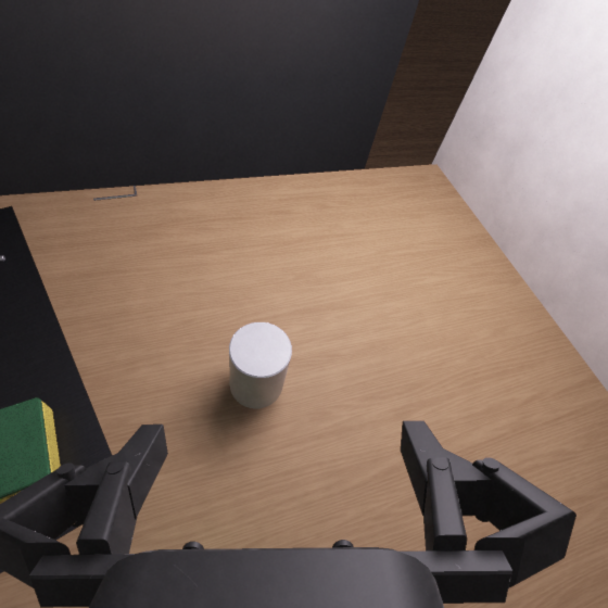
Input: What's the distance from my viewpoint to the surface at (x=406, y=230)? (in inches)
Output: 22.4
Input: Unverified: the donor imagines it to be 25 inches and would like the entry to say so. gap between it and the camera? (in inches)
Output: 22.4
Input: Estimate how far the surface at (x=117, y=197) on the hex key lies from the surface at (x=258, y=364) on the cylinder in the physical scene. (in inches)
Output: 13.6
